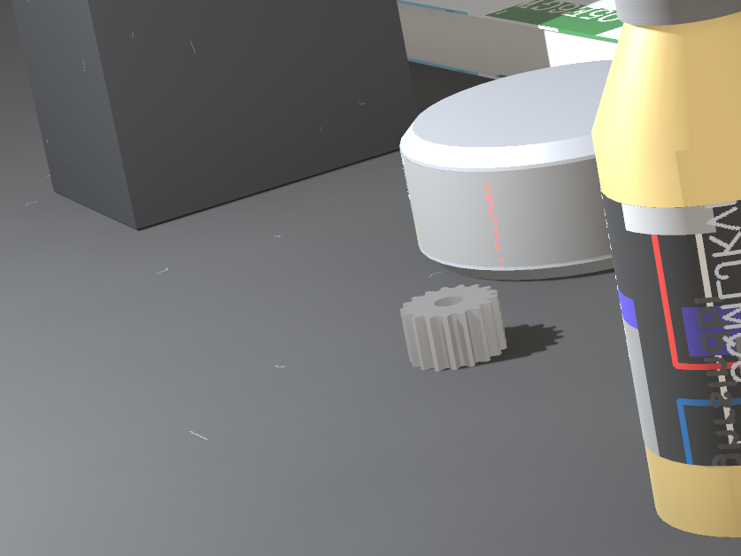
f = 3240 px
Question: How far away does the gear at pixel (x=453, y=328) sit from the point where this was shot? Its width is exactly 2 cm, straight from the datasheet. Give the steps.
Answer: Real size ≈ 2.0 cm (as stated)
Endpoints: (405, 336), (501, 319)
Size in pixels = √((501 - 405)² + (336 - 319)²) = 97 px
Depth = focal length × real size / size in pixels = 3240 × 2.0 / 97 = 66.8 cm
